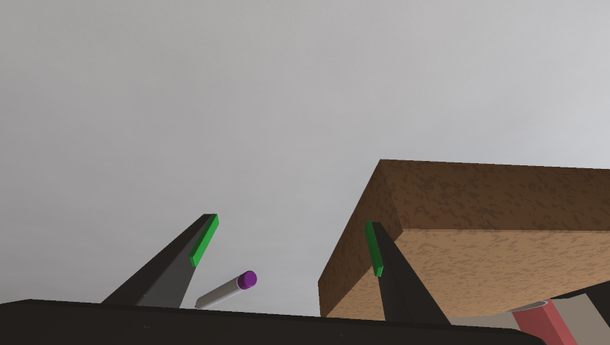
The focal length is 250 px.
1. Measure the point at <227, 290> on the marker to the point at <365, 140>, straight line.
Somewhere around 23.9 cm.
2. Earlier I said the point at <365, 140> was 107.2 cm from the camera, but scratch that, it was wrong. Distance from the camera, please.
12.9 cm from the camera.
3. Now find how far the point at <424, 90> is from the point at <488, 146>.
That's roughly 6 cm.
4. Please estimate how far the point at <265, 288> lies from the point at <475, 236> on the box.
They're about 26.9 cm apart.
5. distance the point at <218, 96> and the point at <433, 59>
I'd say 8.6 cm.
